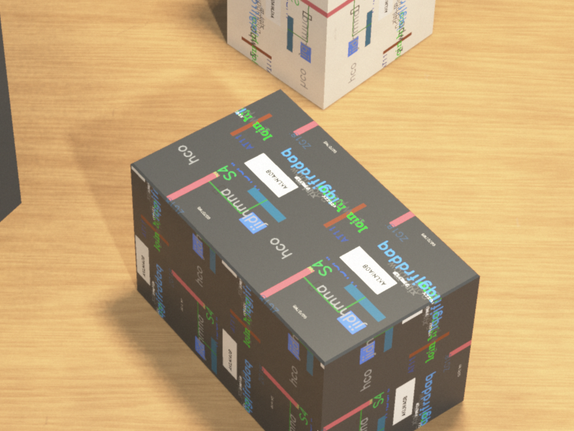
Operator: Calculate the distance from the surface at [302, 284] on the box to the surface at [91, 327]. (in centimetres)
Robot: As the crow flies, the surface at [302, 284] on the box to the surface at [91, 327] is 11.6 centimetres.
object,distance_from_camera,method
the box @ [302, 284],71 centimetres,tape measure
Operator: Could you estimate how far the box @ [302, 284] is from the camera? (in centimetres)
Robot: The z-distance from the camera to the box @ [302, 284] is 71 centimetres.
